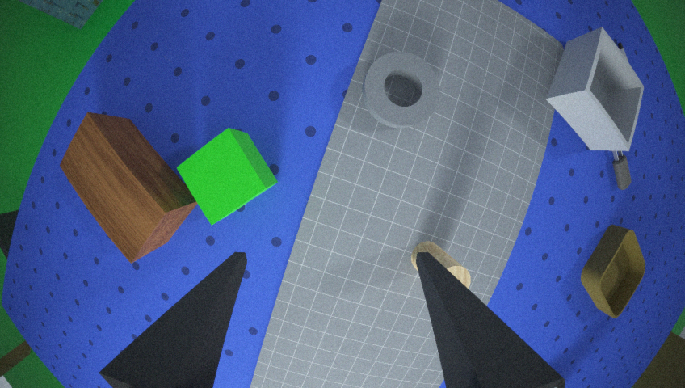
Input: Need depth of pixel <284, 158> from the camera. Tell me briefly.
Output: Pixel <284, 158> sits 0.244 m from the camera.
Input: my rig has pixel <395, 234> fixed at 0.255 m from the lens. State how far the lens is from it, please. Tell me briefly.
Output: The z-distance from the camera to pixel <395, 234> is 0.255 m.
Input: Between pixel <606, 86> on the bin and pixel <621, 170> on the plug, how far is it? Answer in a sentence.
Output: The direct distance between pixel <621, 170> on the plug and pixel <606, 86> on the bin works out to 0.106 m.
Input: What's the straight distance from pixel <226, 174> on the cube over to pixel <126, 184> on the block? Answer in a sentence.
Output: The direct distance between pixel <226, 174> on the cube and pixel <126, 184> on the block works out to 0.082 m.
